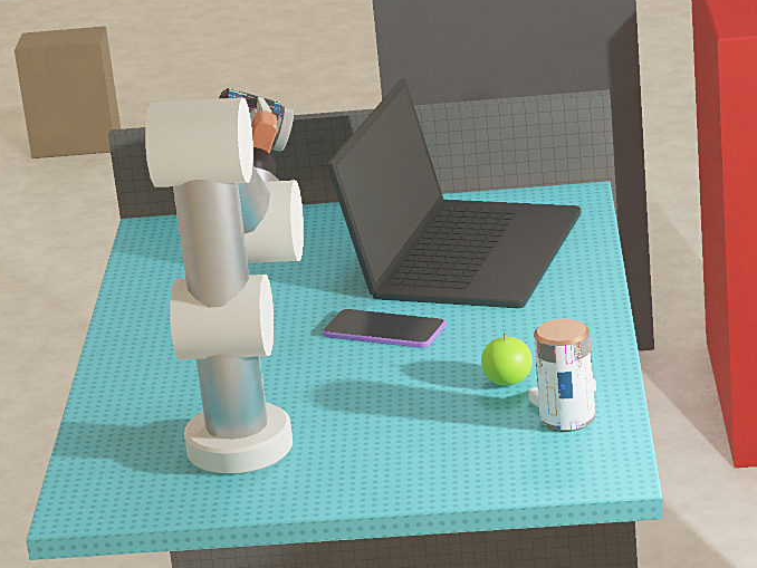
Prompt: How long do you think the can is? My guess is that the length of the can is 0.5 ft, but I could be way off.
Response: That's around 0.4 ft.

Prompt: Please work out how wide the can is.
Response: 0.2 ft wide.

